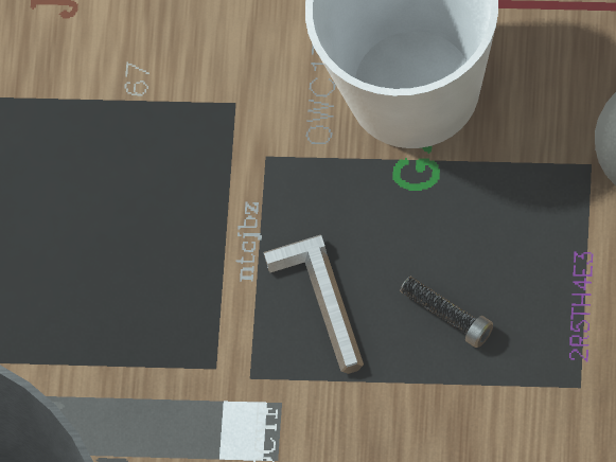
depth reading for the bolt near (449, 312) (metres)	2.5
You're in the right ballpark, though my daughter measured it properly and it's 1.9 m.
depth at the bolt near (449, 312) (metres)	1.9
